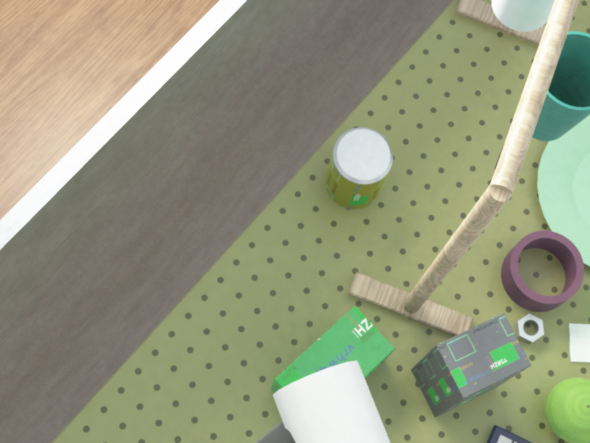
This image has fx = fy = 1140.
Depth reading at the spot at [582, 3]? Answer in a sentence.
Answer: The spot at [582, 3] sits about 159.3 cm away.
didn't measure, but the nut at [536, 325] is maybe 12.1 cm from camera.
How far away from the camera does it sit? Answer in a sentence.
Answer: I'd estimate 143.8 cm.
